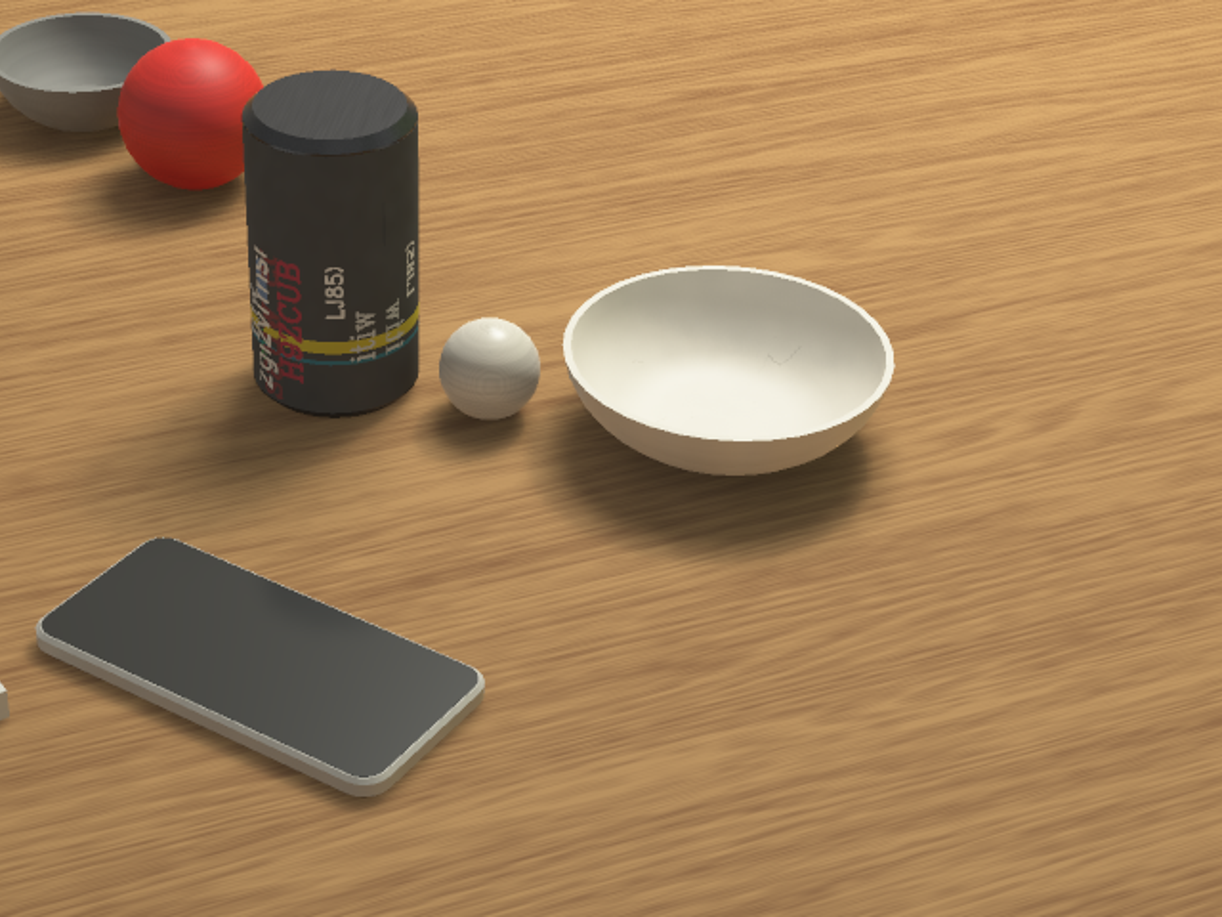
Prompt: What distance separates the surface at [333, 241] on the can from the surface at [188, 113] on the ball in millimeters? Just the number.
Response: 186

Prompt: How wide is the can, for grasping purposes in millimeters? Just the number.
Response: 64

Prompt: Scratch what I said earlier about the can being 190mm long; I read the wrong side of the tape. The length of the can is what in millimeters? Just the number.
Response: 133

